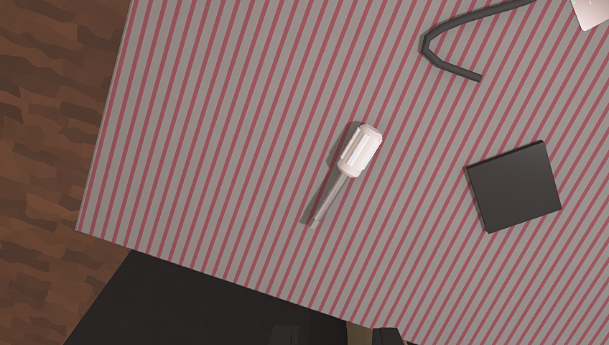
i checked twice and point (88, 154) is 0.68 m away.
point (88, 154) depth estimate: 0.68 m.
